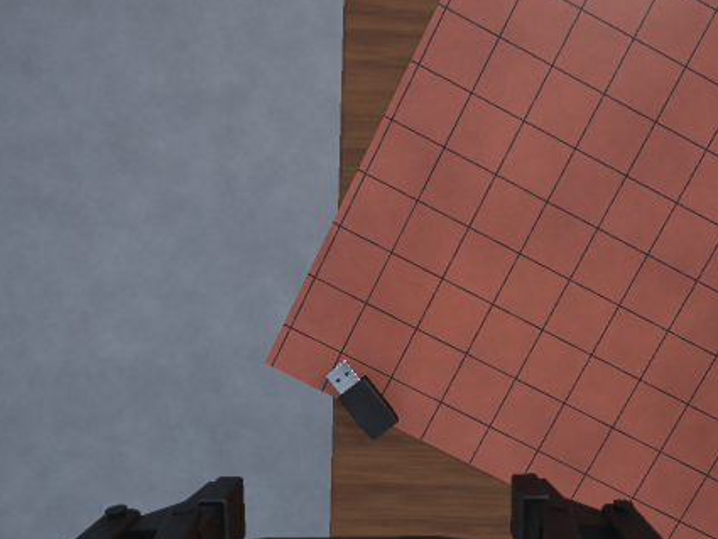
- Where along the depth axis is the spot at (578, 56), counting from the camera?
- 24.9 centimetres.
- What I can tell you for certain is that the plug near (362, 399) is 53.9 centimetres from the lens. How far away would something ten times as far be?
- 539 centimetres.
